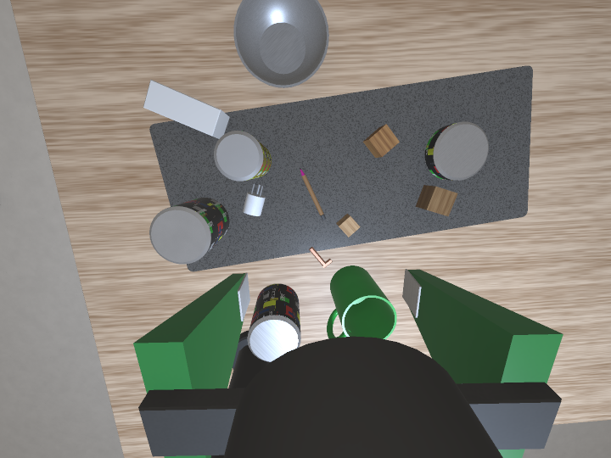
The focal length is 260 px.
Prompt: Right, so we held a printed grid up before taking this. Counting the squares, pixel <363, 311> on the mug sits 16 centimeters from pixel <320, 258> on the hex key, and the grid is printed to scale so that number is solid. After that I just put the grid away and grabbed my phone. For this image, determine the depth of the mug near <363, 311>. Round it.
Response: In camera coordinates, the mug near <363, 311> has a depth of 61 centimeters.

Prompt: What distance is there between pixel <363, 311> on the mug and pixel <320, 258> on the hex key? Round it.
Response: From pixel <363, 311> on the mug to pixel <320, 258> on the hex key it is 16 centimeters.

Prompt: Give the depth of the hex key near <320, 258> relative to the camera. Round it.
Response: The distance from the camera to the hex key near <320, 258> is 62 centimeters.

